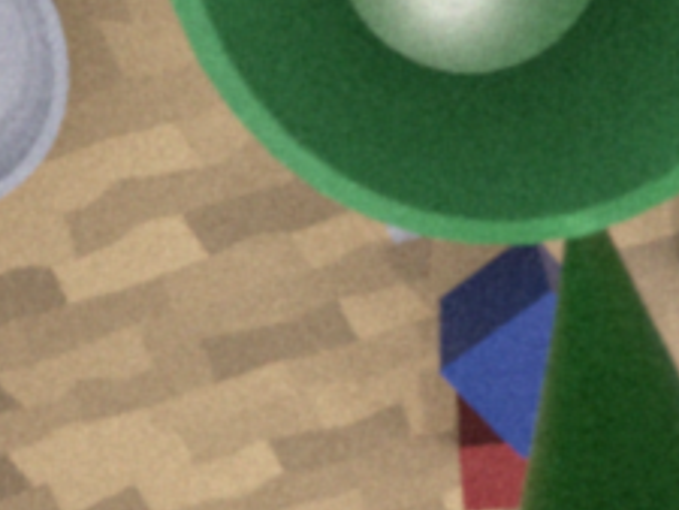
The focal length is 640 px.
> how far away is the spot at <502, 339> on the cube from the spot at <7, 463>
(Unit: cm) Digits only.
16
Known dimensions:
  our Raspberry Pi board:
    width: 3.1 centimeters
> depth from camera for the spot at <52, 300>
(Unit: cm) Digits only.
20.3
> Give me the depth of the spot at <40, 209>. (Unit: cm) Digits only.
19.1
